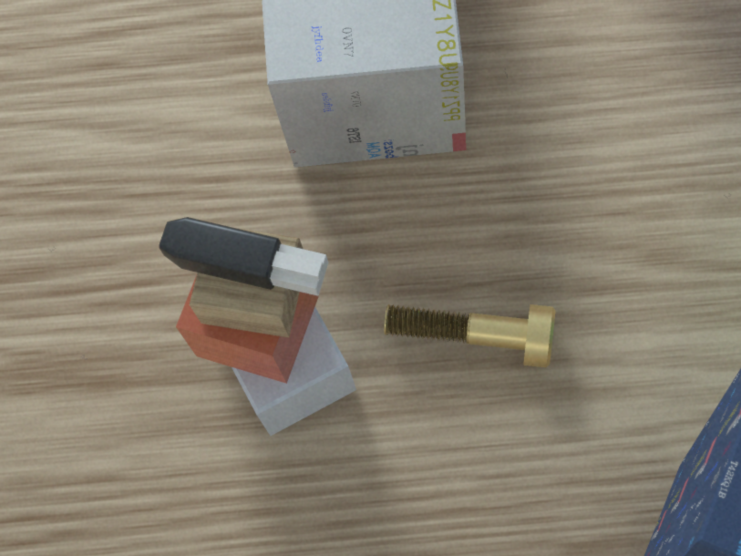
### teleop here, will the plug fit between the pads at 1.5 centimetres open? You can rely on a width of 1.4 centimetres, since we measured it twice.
yes

